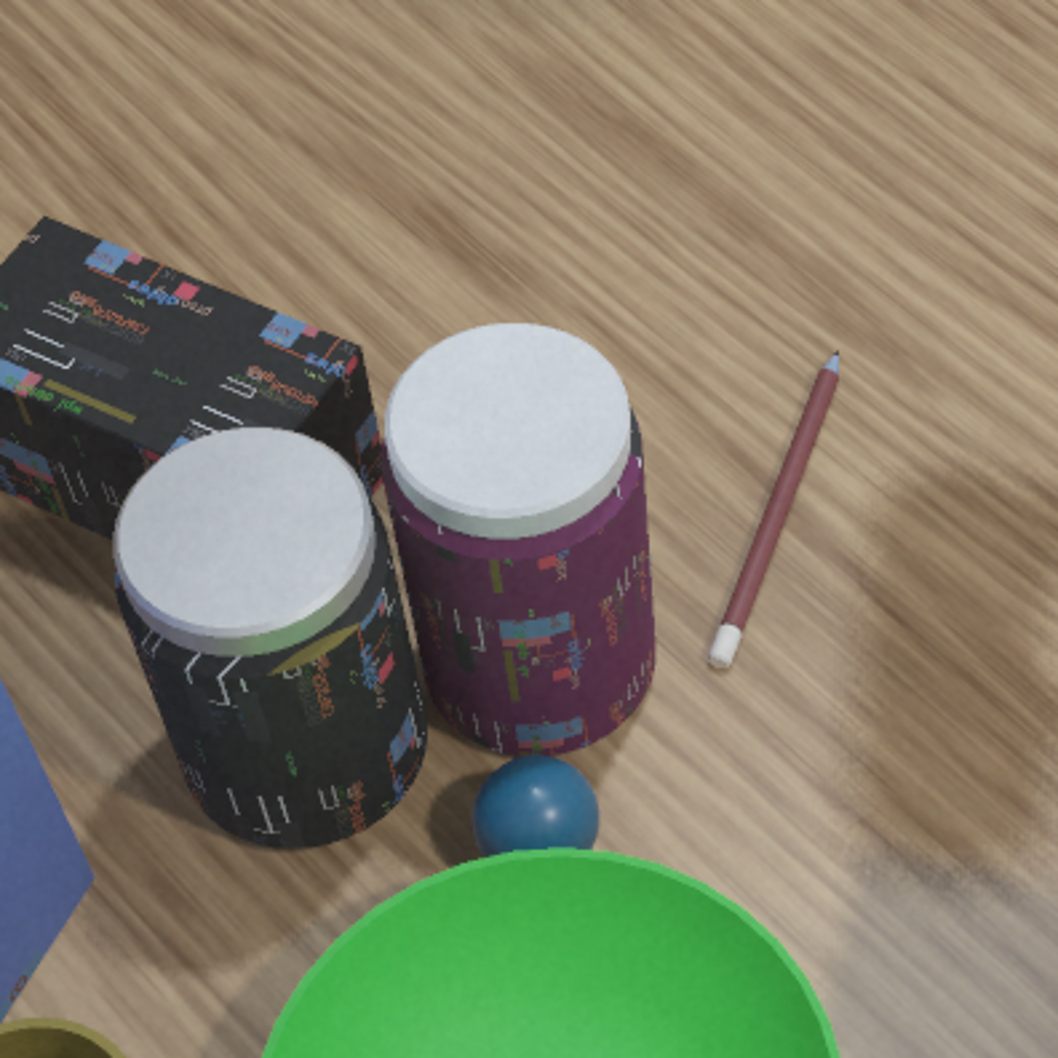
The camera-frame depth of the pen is 943 mm.
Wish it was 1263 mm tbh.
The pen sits 943 mm from the camera.
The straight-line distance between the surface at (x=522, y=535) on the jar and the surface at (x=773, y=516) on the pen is 177 mm.
